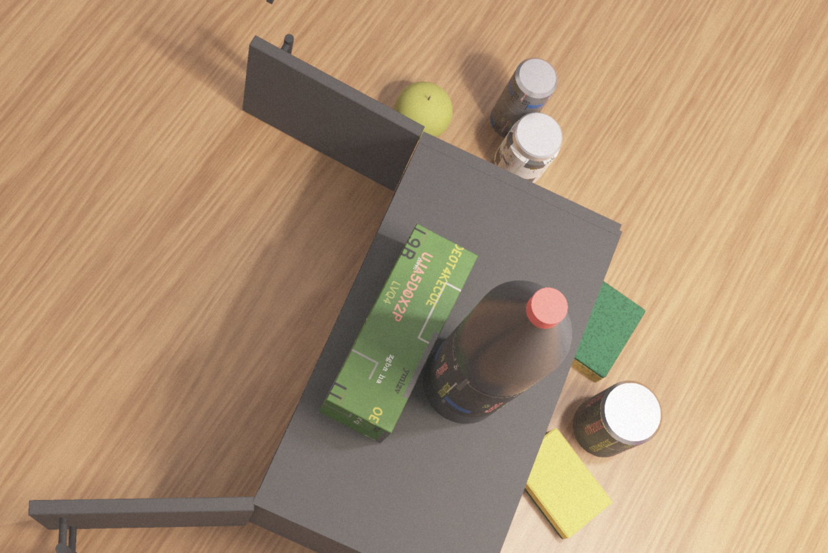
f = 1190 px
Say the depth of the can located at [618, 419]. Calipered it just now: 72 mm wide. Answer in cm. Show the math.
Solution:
True span ≈ 7.2 cm (from the question)
Endpoints: (602, 390), (631, 448)
Span in pixels = √((631 - 602)² + (448 - 390)²) = 65 px
Depth = focal length · true span / span in pixels = 1190 · 7.2 / 65 = 131.8 cm
